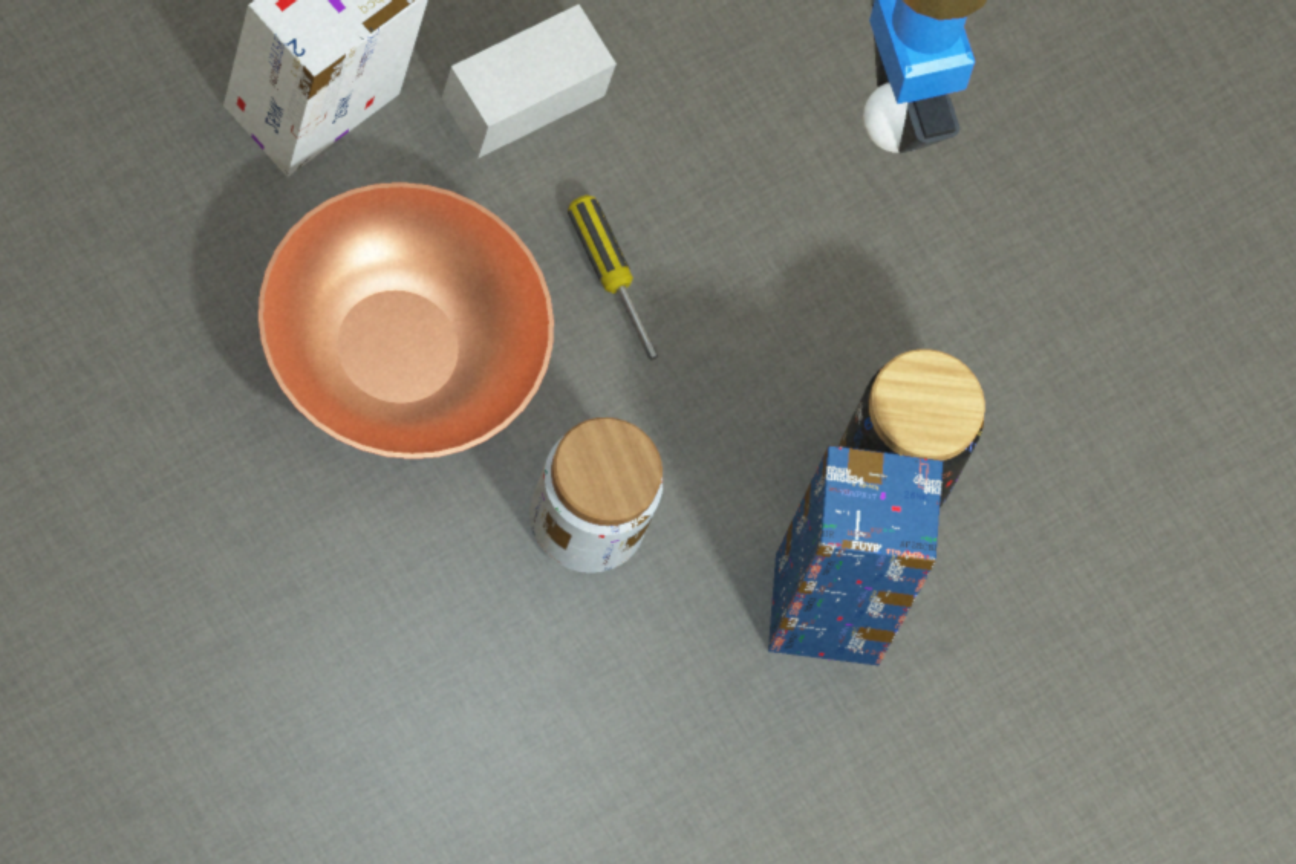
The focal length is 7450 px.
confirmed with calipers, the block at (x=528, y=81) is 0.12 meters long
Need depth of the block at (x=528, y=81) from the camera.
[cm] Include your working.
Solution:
Physical span ≈ 12.0 cm (from the question)
Endpoints: (454, 117), (601, 44)
Apparent span = √((601 − 454)² + (117 − 44)²) = 164 px
Distance = focal length × physical span ÷ apparent span = 7450 × 12.0 ÷ 164 = 545.1 cm
